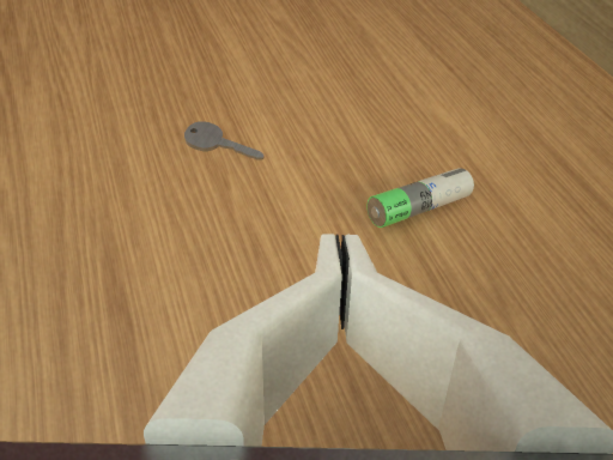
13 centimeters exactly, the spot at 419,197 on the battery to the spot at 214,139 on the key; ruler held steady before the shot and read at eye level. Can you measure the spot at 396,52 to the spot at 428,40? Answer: approx. 5 centimeters
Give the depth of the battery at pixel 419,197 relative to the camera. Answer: approx. 21 centimeters
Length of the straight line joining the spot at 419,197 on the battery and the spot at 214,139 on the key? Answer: 13 centimeters
